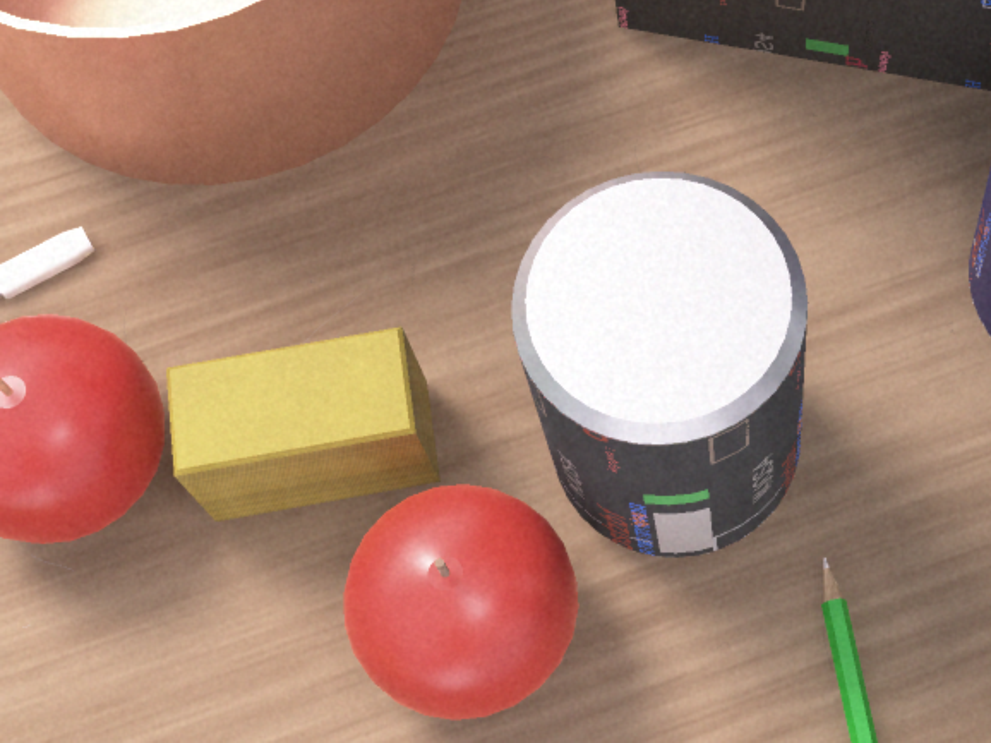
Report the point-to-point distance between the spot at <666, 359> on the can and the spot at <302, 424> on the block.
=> 12.2 cm.
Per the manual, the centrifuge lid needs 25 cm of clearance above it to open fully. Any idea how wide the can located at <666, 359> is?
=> 6.9 cm.
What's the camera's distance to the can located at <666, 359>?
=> 47.4 cm.
